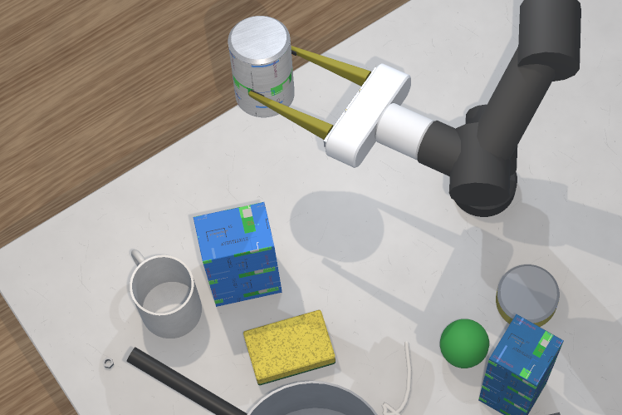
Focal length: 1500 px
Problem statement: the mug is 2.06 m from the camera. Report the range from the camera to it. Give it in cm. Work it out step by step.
Depth = 206.0 cm (your figure)
There's nothing to calculate: the depth is 206.0 cm.
